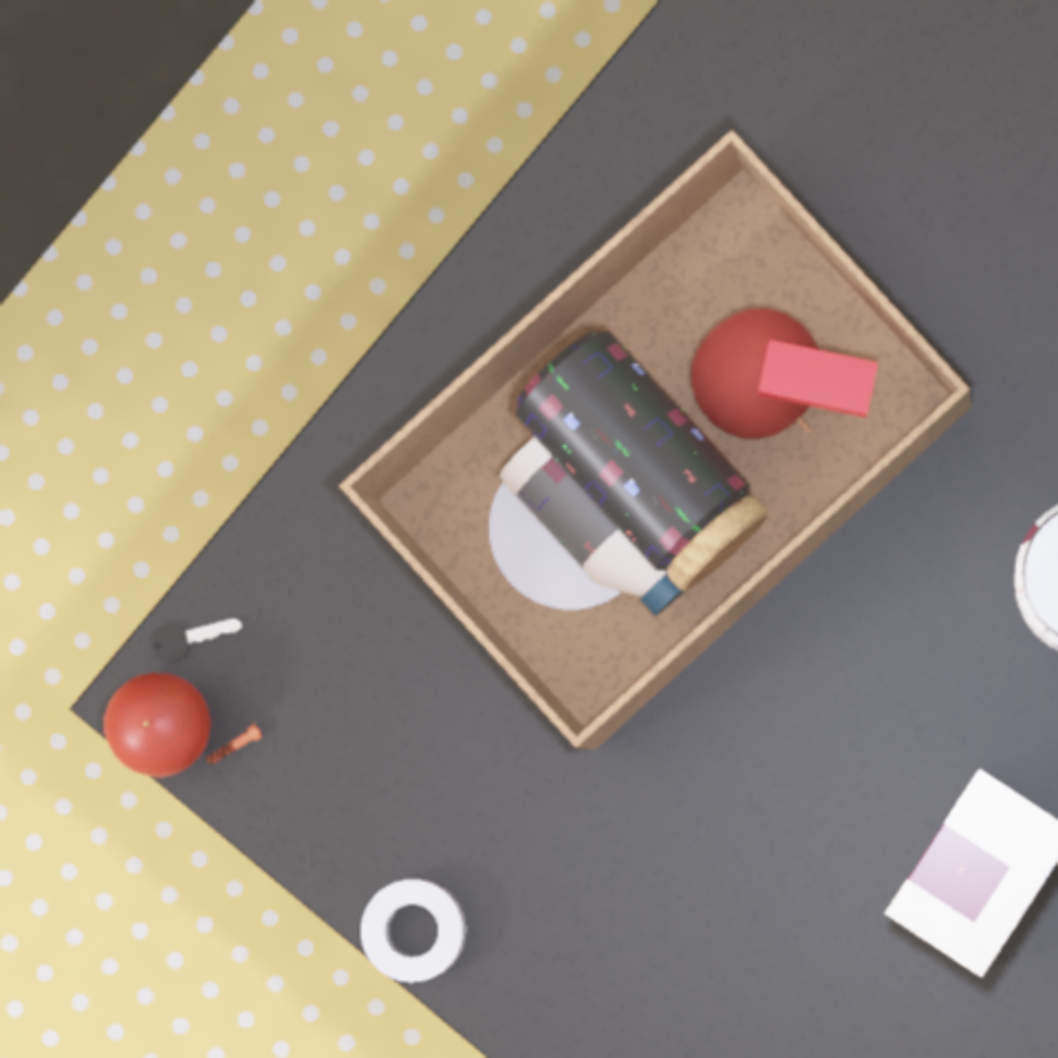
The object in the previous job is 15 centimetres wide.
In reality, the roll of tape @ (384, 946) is 6 centimetres wide.
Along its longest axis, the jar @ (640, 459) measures 15 centimetres.
